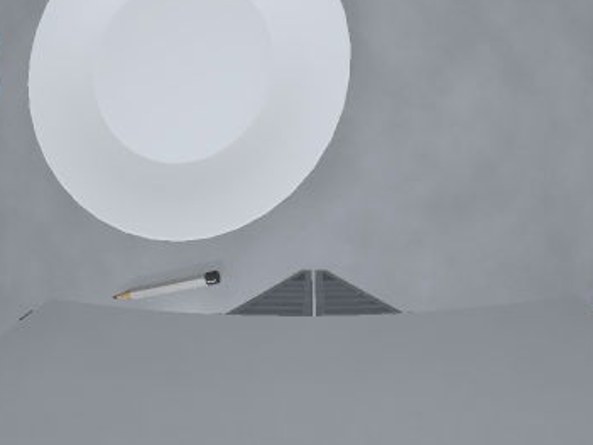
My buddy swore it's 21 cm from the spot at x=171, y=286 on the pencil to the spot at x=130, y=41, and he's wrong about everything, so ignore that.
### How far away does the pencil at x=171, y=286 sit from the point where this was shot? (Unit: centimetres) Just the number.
30.5

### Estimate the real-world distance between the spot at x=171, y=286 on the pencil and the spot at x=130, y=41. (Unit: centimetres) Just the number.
18.8

